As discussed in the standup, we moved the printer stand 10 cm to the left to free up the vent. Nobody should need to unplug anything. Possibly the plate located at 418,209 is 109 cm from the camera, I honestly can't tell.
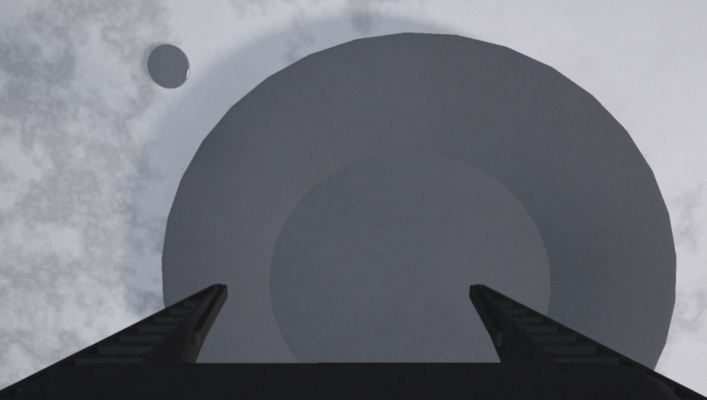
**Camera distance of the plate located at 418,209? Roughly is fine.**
~23 cm

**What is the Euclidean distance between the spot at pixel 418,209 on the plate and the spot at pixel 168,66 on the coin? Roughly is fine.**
~15 cm

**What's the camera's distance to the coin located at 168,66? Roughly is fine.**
~23 cm

